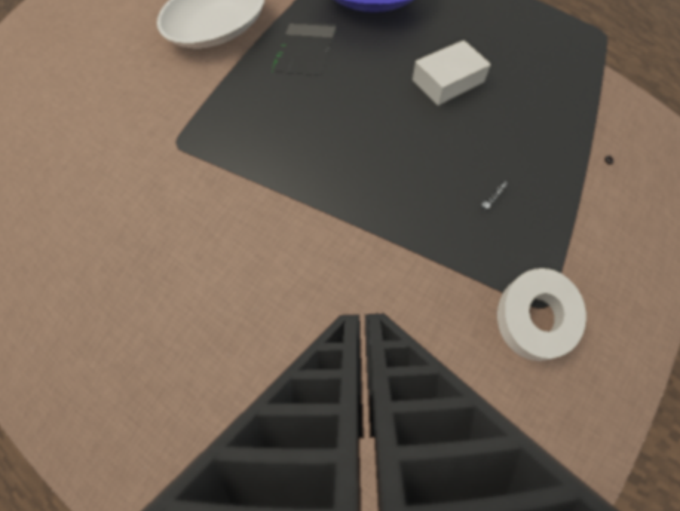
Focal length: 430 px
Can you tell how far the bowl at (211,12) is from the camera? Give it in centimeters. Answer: 46.1 cm
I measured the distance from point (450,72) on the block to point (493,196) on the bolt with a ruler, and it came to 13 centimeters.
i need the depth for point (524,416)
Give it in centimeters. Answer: 29.4 cm
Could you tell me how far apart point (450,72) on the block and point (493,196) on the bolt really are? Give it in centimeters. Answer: 13 cm
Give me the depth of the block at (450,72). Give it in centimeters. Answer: 37.6 cm
